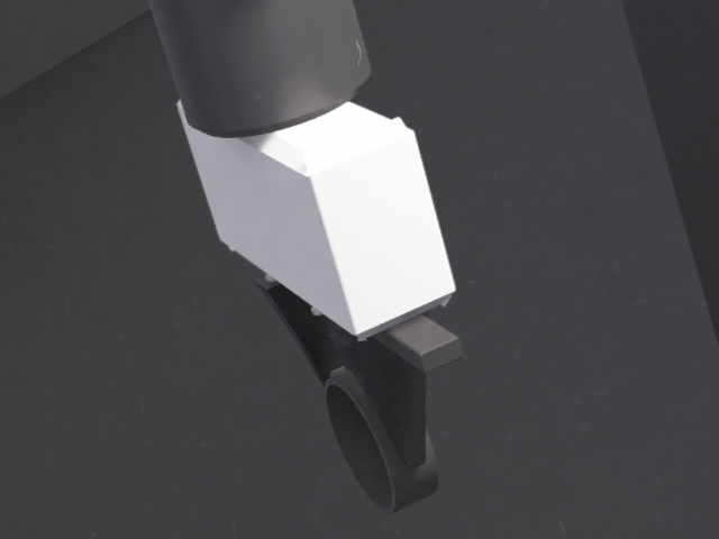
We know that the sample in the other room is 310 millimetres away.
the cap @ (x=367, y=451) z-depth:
523 millimetres.
